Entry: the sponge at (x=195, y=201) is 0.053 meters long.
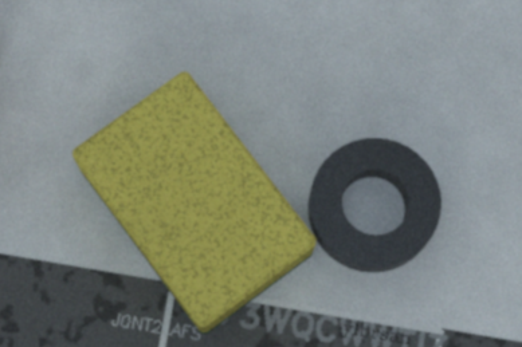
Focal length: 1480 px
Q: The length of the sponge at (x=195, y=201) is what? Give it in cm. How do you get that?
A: Real size ~ 5.3 cm (from the question)
There's nothing to calculate: the length is 5.3 cm.
